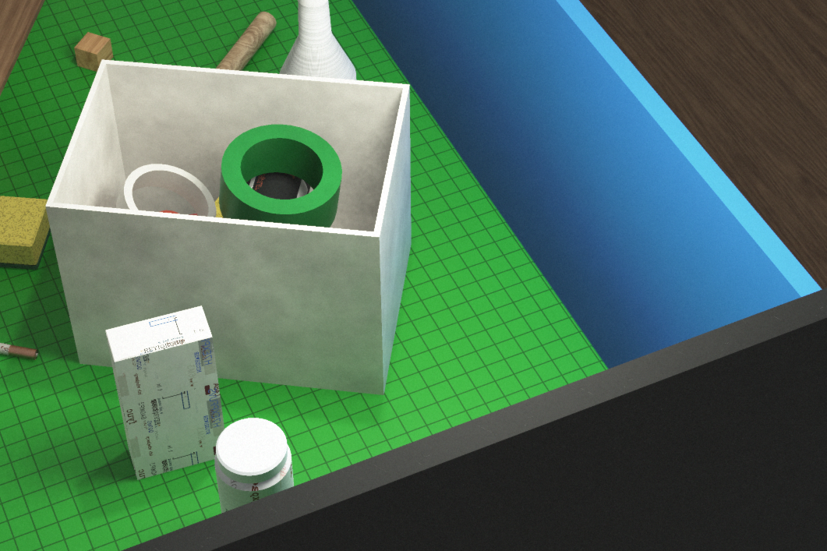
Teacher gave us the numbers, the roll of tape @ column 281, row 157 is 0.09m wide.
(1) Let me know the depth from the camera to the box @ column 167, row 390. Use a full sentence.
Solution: The box @ column 167, row 390 sits 1.29m from the camera.
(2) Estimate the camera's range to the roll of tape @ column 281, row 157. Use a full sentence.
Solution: The depth of the roll of tape @ column 281, row 157 is 1.39m.
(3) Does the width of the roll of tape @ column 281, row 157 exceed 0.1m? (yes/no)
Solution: No
